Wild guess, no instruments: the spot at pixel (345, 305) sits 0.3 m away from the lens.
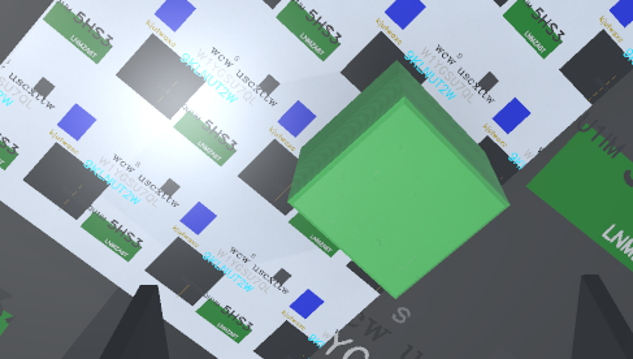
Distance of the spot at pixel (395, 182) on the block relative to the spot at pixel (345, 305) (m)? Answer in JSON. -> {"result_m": 0.082}
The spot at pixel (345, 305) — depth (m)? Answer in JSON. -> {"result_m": 0.243}
